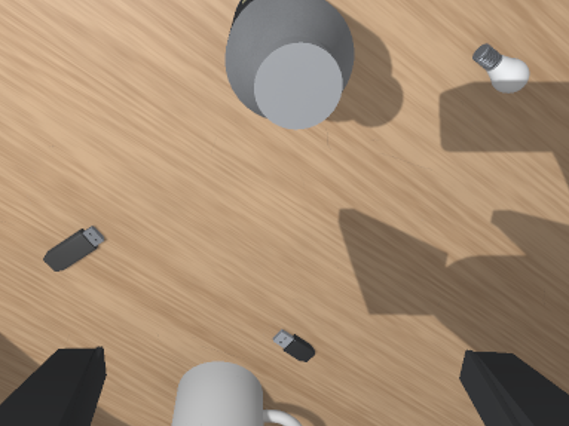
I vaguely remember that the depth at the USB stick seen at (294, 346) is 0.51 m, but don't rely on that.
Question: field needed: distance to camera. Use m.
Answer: 0.42 m

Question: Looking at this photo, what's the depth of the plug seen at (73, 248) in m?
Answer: 0.367 m

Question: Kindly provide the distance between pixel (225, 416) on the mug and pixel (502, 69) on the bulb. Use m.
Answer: 0.303 m

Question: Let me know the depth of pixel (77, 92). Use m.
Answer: 0.321 m

